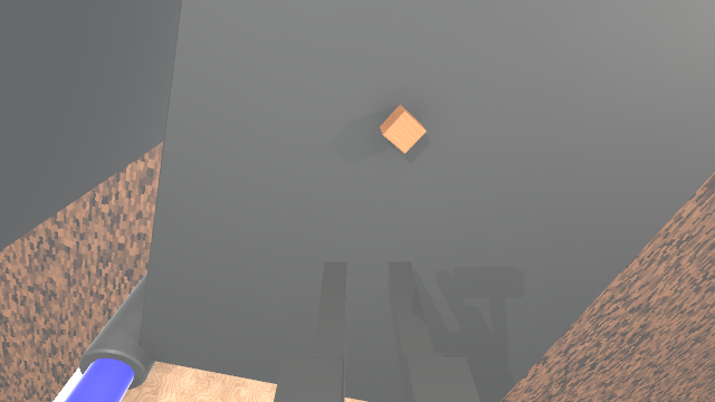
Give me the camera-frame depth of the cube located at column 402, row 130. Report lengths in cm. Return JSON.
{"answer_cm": 31.7}

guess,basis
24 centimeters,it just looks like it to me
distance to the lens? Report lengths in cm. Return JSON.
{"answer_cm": 31.7}

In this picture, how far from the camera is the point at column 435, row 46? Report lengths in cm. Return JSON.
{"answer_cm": 31.2}

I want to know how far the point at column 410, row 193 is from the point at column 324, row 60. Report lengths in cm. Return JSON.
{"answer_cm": 16.8}

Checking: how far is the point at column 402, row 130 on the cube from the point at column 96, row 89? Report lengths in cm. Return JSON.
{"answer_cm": 69.6}

